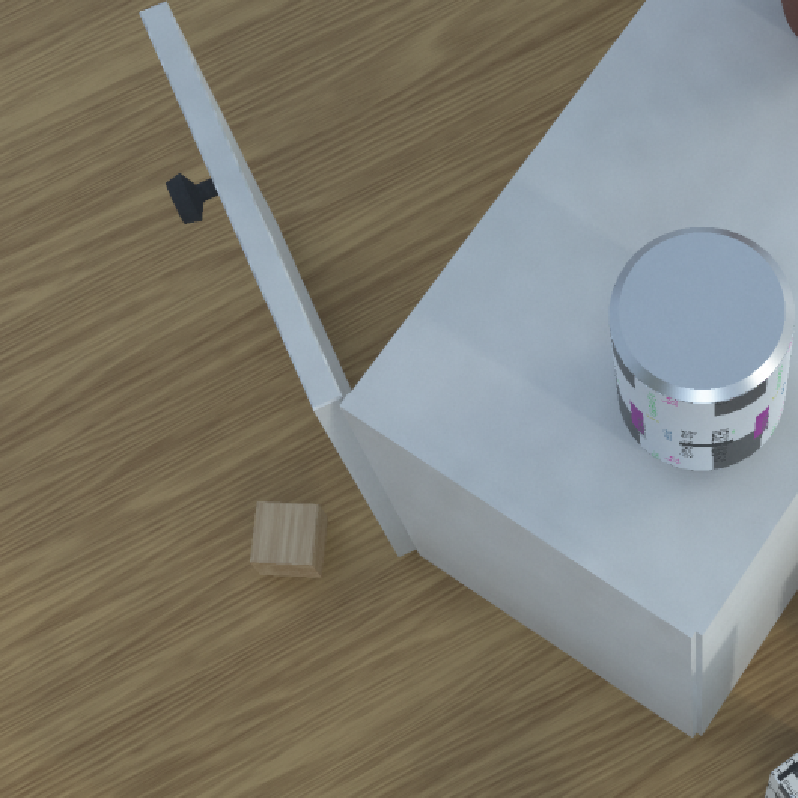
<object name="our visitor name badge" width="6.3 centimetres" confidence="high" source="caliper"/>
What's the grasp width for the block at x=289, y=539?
about 4 centimetres
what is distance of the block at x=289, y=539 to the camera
about 119 centimetres
